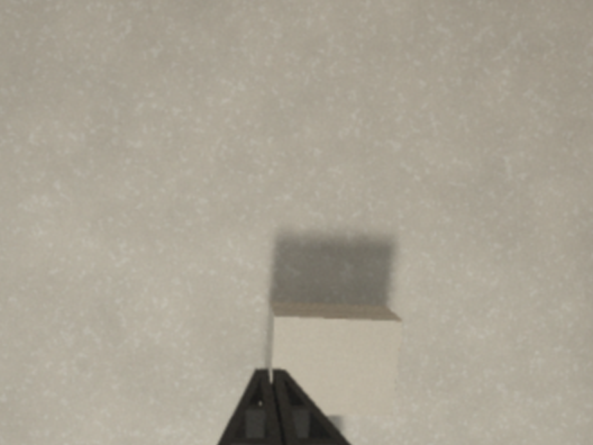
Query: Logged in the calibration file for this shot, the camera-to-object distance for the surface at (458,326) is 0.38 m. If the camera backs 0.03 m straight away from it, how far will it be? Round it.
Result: 0.41 m.
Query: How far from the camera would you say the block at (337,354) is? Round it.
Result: Roughly 0.33 m.
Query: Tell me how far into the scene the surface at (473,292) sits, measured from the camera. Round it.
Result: Roughly 0.38 m.
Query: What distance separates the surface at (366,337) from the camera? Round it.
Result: Roughly 0.33 m.
